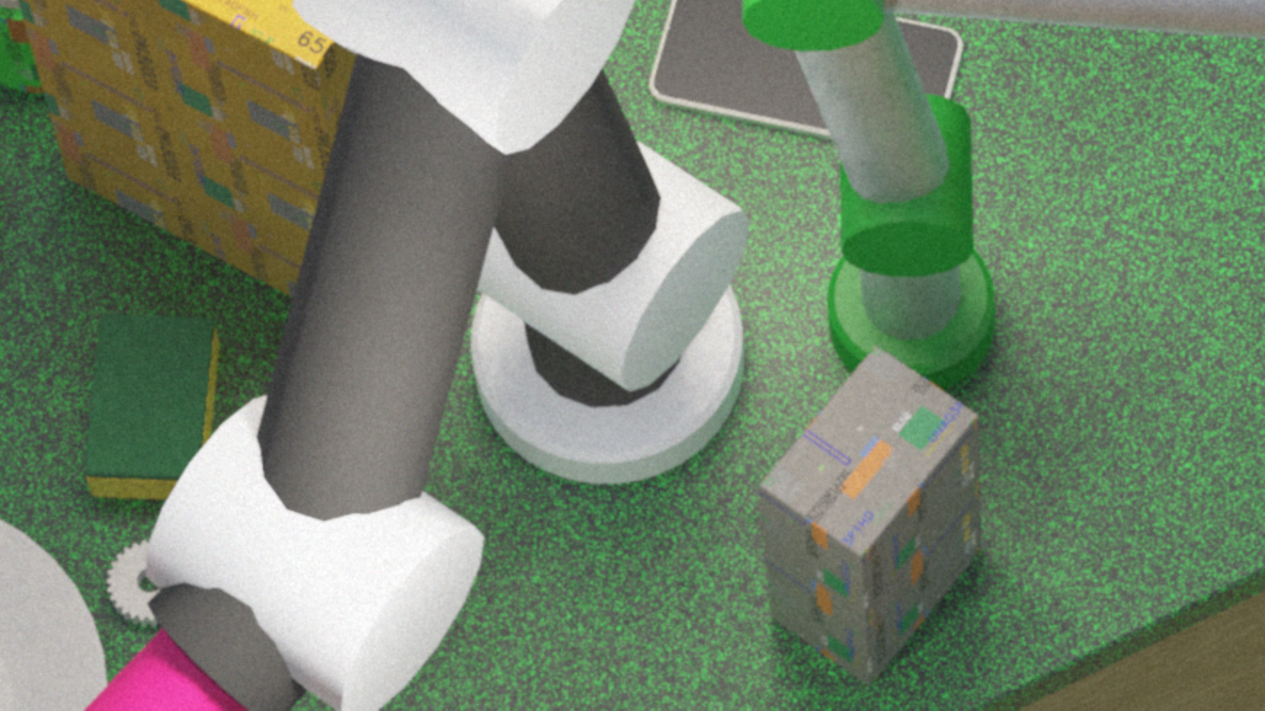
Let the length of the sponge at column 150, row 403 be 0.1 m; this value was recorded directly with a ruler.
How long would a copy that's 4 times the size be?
0.4 m.
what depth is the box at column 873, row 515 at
Approx. 3.68 m.
